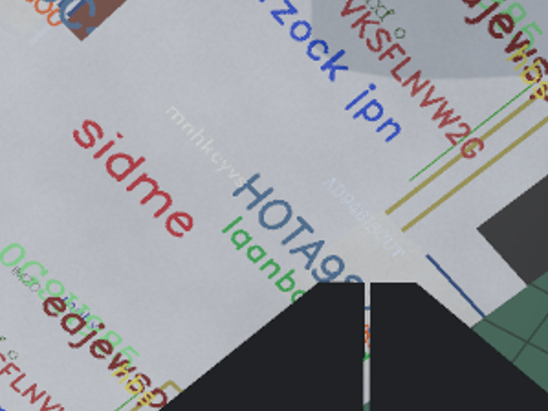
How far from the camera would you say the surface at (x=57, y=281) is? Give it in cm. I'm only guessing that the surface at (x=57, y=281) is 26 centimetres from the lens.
The depth is 21.7 centimetres.
